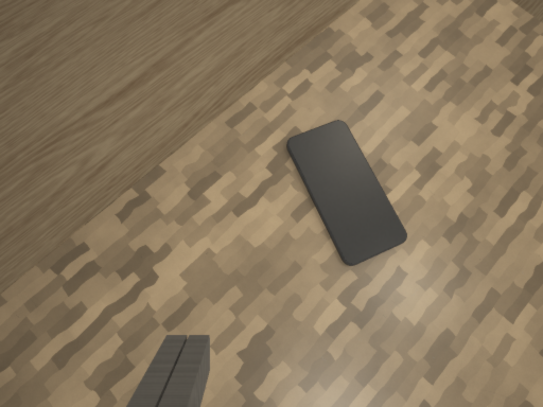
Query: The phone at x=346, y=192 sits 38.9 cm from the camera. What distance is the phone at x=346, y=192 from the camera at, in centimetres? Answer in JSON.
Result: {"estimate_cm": 38.9}
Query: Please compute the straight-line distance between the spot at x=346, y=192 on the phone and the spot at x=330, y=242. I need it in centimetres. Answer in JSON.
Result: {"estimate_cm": 5.6}
